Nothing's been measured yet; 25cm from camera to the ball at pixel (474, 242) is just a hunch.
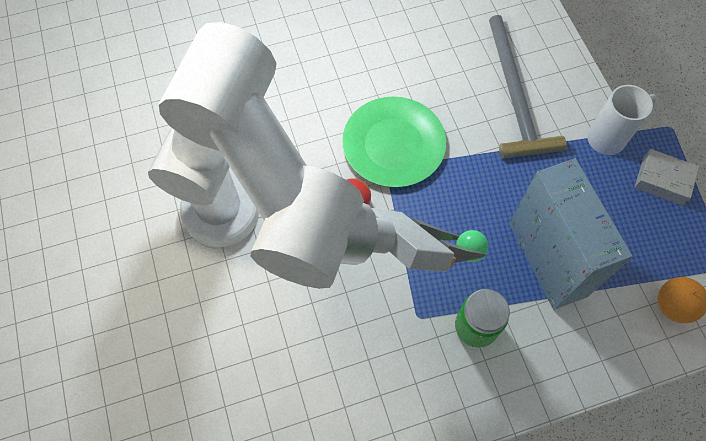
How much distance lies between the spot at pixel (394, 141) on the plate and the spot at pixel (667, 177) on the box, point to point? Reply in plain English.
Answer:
The segment joining the spot at pixel (394, 141) on the plate and the spot at pixel (667, 177) on the box has a length of 45.9cm.
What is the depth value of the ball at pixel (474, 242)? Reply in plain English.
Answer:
Measured from the camera, the ball at pixel (474, 242) is 86.6cm away.
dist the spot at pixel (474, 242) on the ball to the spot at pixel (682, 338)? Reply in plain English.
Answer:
Measured in 3D, the distance from the spot at pixel (474, 242) on the ball to the spot at pixel (682, 338) is 41.5cm.
